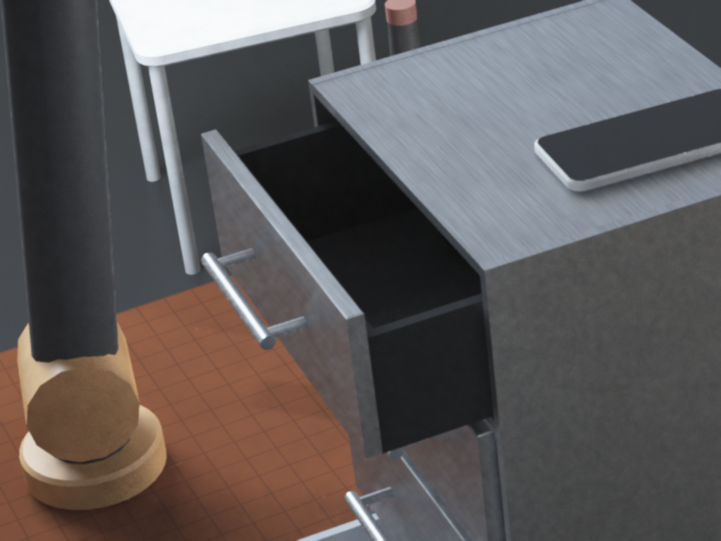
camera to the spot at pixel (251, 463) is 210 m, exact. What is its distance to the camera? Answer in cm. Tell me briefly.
210 m can't be right. It looks like about 206 centimetres.
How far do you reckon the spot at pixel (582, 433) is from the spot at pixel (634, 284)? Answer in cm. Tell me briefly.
I get 11 centimetres.
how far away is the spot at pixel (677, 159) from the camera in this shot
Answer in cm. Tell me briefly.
It's roughly 145 centimetres from the lens.
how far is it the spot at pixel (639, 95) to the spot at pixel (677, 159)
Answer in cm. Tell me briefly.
About 11 centimetres, straight-line.
